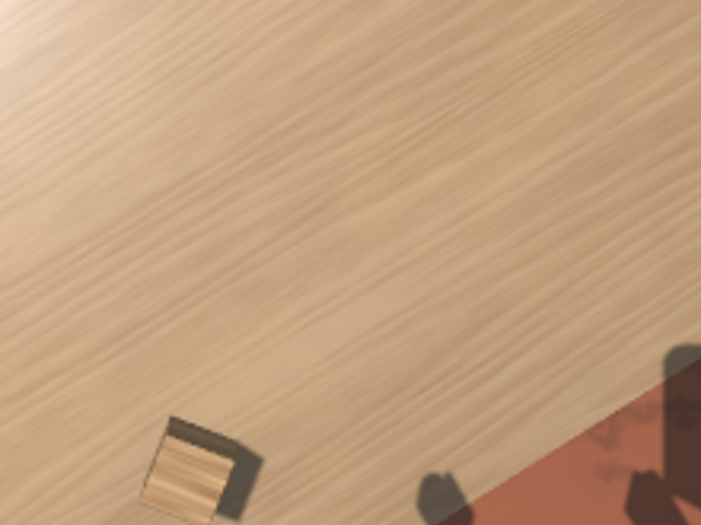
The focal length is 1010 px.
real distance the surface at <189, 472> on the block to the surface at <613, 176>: 15.3 centimeters
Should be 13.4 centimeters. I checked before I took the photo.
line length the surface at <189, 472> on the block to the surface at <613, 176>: 13.4 centimeters
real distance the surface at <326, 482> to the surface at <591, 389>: 7.5 centimeters
